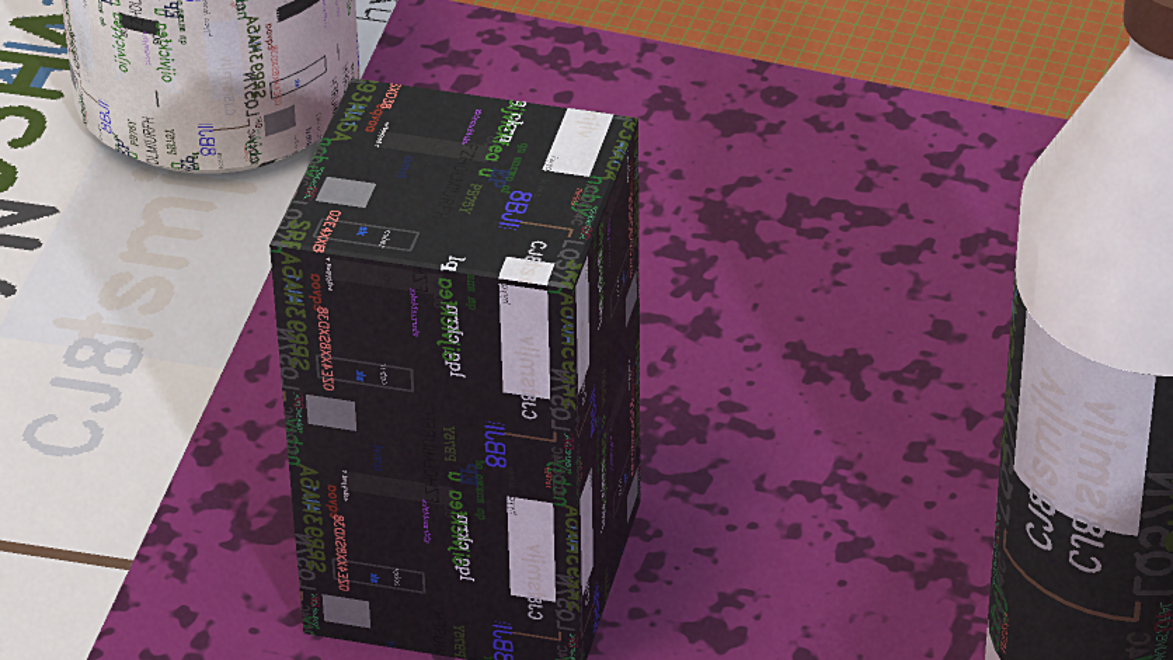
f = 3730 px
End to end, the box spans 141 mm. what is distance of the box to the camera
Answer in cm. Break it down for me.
Actual size = 14.1 cm (as stated)
Endpoints: (453, 92), (456, 657)
Size in the image = sqrt((456 - 453)**2 + (657 - 92)**2) = 565 px
Distance from the camera = focal length * actual size / size in the image = 3730 * 14.1 / 565 = 93.1 cm
